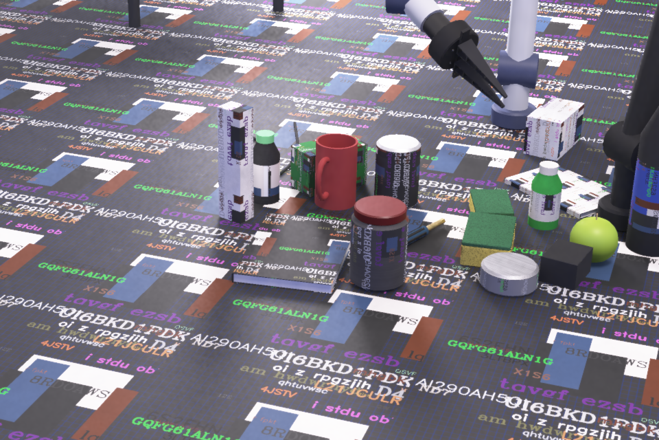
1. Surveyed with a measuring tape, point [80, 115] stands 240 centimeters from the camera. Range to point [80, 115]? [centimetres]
240 centimeters
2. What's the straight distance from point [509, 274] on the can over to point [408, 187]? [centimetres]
31 centimeters
